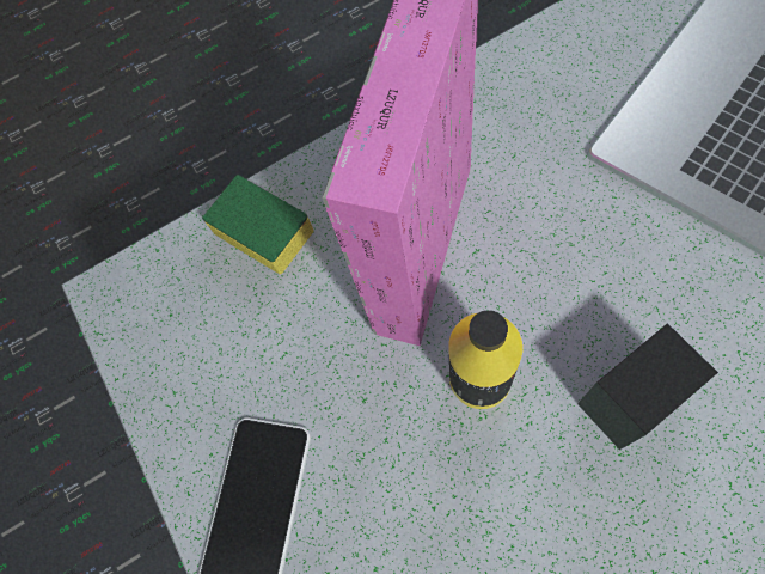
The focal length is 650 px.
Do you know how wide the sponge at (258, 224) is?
~7cm

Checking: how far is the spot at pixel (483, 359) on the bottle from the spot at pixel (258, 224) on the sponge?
~30.9cm

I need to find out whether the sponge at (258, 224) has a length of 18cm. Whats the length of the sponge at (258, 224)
~10.7cm

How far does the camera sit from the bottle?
~52.1cm

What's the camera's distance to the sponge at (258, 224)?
~70.3cm

